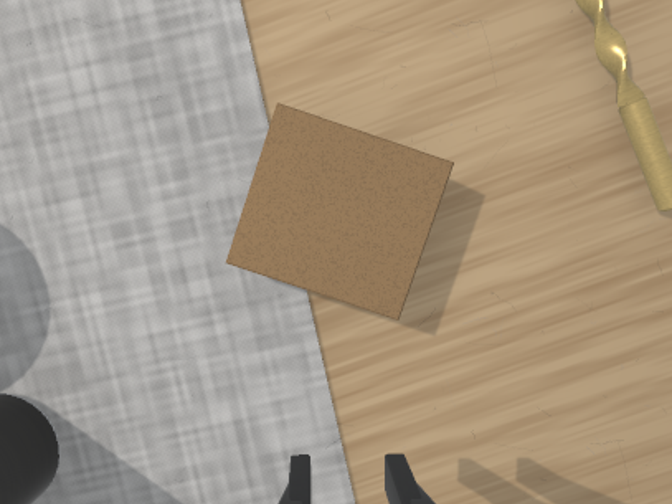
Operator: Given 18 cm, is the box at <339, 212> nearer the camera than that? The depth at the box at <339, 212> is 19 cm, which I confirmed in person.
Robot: no
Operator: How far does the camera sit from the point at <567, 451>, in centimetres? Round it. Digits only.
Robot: 23
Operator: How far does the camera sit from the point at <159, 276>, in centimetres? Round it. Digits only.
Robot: 21
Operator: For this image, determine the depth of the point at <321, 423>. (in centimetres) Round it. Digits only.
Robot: 22
